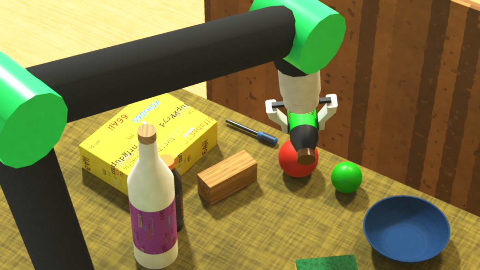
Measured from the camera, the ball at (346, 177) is 2.1 m away.
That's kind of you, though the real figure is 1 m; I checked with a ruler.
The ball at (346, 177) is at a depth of 1 m.
